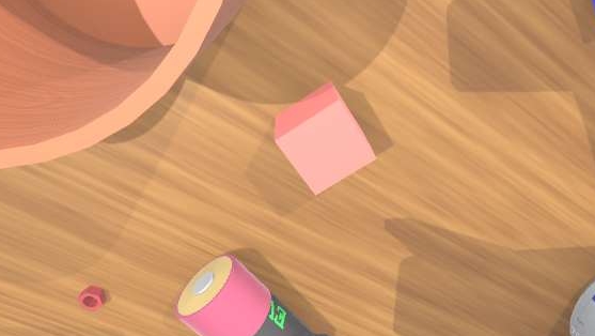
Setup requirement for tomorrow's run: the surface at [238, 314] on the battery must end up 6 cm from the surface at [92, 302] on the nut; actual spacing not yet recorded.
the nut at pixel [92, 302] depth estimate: 19.9 cm
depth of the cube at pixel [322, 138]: 14.3 cm
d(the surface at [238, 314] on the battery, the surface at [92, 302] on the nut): 7.8 cm
